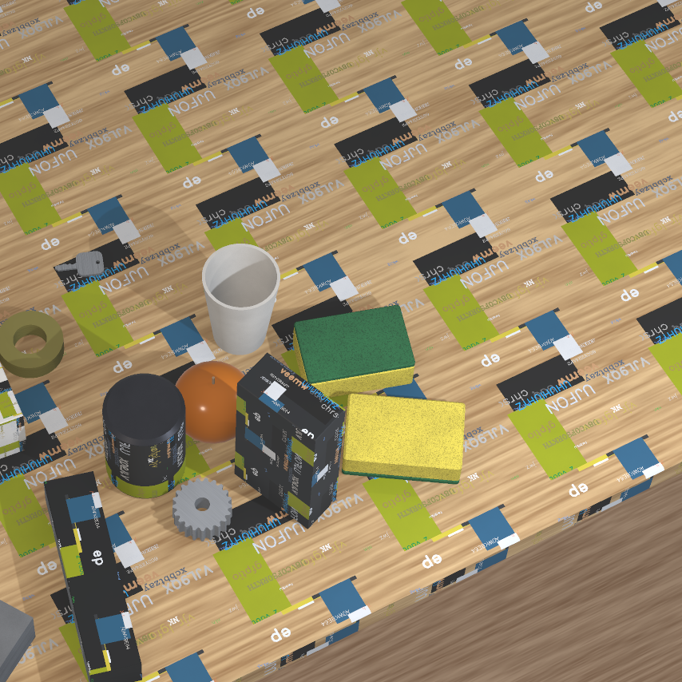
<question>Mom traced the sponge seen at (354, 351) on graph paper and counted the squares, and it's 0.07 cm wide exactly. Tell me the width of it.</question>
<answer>Roughly 0.07 meters. The 0.07 cm figure must have the wrong number or unit.</answer>
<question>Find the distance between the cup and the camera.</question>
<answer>About 2.42 meters.</answer>
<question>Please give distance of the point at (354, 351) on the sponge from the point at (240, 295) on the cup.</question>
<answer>About 0.13 meters.</answer>
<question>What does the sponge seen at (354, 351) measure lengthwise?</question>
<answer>About 0.11 meters.</answer>
